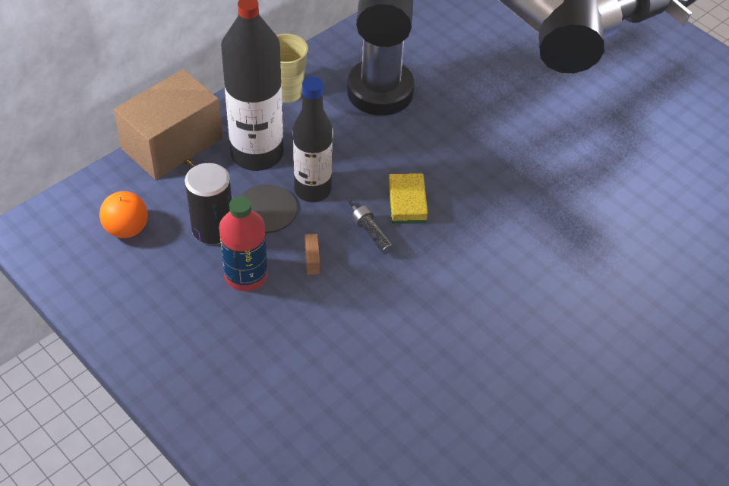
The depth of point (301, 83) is 6.2 feet.
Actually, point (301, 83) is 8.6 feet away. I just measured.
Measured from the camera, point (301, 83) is 8.6 feet away.
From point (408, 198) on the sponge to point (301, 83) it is 1.4 feet.
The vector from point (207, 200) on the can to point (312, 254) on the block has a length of 0.8 feet.
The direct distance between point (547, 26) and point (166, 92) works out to 2.9 feet.
